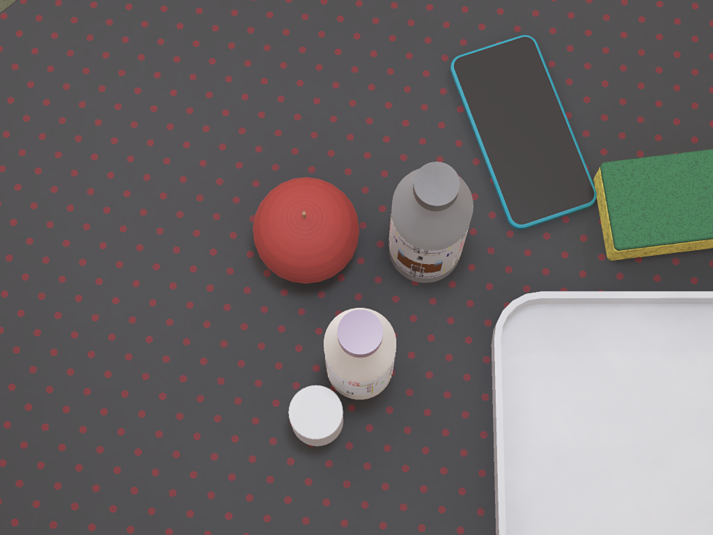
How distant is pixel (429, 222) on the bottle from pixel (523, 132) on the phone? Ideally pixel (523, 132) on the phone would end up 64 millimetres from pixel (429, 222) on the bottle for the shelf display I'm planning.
Approx. 184 millimetres
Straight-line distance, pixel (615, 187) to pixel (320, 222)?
Approx. 224 millimetres
